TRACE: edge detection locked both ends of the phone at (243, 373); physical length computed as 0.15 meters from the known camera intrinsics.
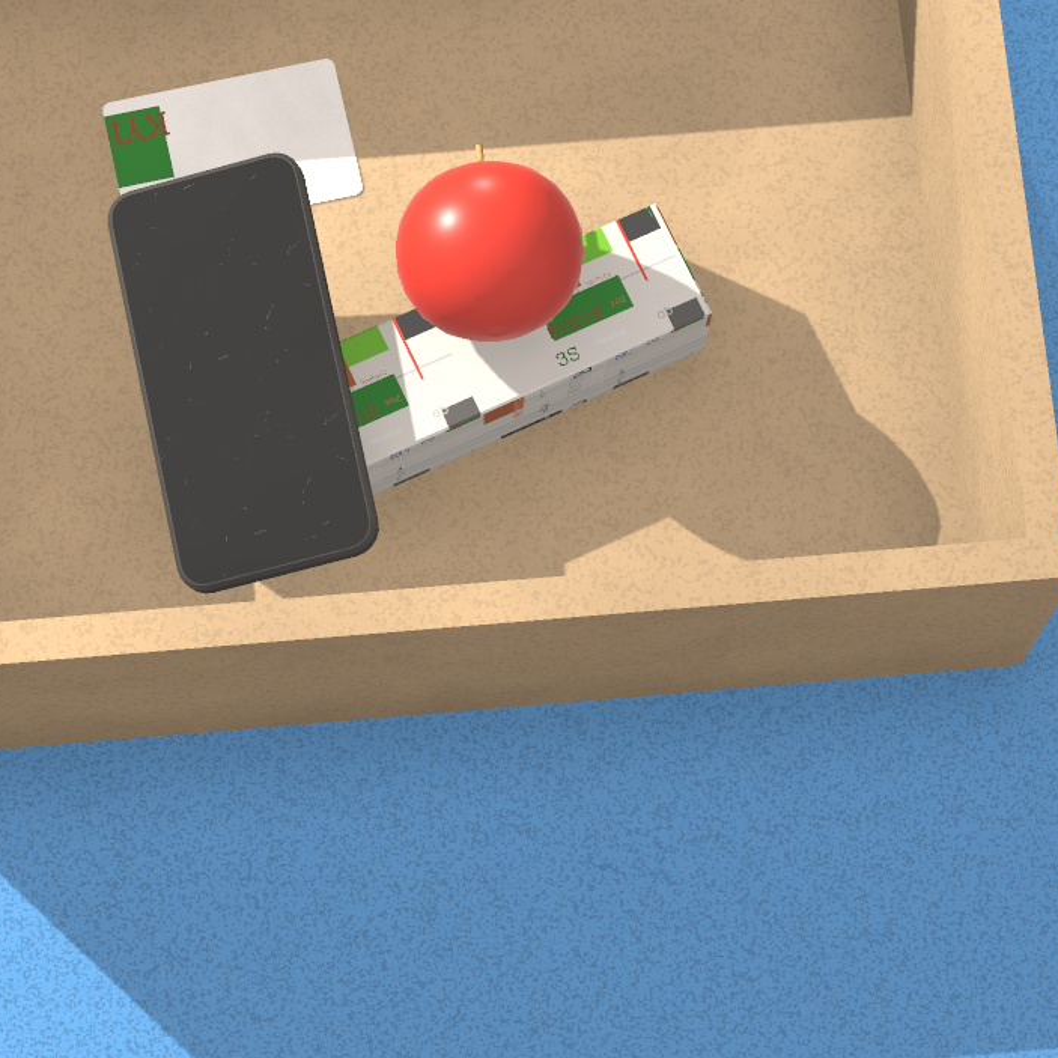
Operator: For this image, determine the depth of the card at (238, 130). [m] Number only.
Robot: 1.48
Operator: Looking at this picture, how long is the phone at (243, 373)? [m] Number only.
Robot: 0.15
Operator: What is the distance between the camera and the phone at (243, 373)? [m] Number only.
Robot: 1.4
